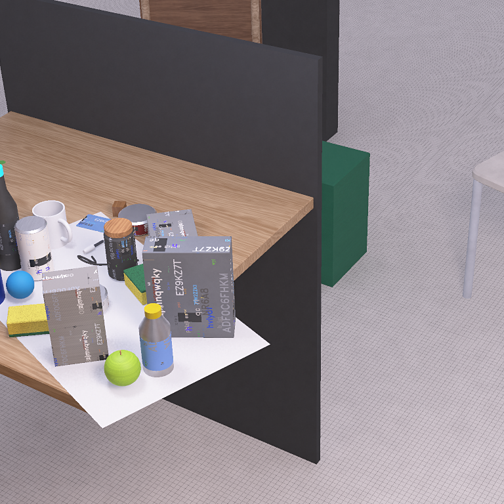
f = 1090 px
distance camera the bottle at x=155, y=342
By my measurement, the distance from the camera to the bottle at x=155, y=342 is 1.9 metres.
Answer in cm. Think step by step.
Depth ≈ 190.0 cm (given)
Answer: 190.0 cm
